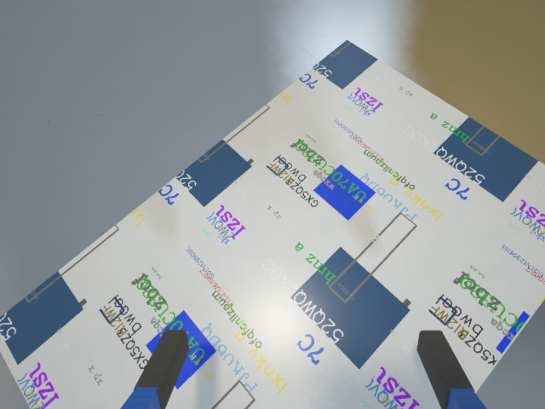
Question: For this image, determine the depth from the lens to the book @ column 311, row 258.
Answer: 6.1 inches

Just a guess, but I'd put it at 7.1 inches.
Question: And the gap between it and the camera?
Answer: 6.1 inches

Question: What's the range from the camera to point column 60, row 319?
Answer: 6.2 inches

